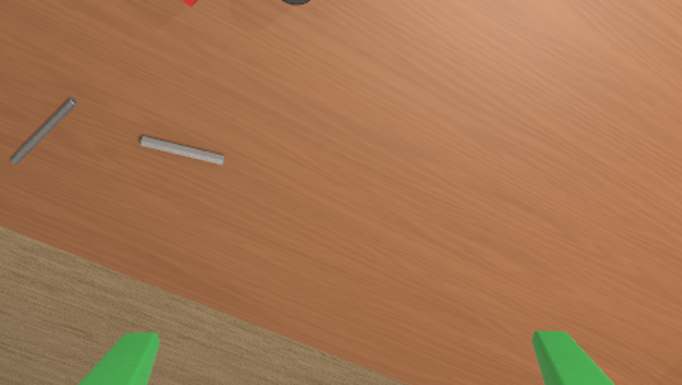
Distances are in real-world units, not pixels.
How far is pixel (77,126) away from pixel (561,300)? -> Close to 46 cm.
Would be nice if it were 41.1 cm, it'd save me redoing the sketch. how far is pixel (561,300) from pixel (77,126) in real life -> That's roughly 46 cm.
